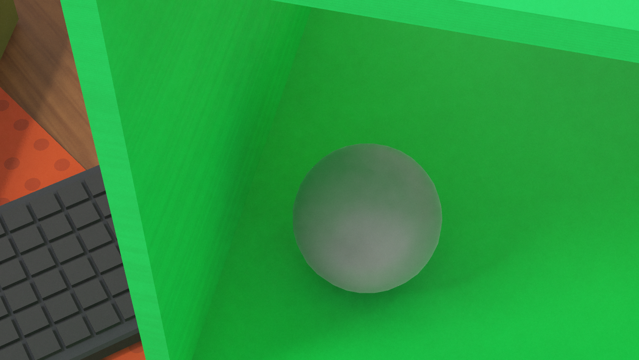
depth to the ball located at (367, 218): 31.8 cm.
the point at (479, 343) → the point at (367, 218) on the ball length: 5.4 cm.
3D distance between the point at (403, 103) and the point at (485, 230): 5.6 cm.
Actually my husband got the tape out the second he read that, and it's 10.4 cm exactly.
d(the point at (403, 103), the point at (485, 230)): 10.4 cm.
